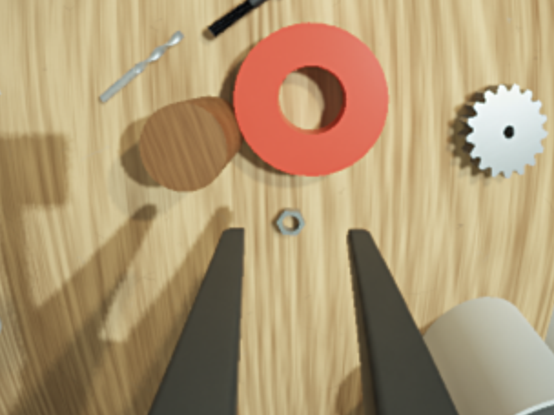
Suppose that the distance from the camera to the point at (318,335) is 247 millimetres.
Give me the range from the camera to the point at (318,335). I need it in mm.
247
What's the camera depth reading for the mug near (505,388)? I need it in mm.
163
